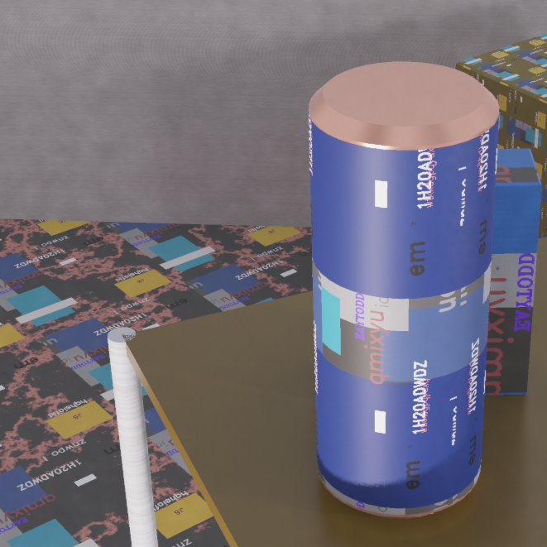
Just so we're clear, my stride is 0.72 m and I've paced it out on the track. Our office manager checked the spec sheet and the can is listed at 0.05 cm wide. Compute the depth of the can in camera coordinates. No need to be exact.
It's about 0.39 m away.
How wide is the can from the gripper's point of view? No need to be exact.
That 0.05 cm doesn't fit this picture. I'd estimate 0.05 m.
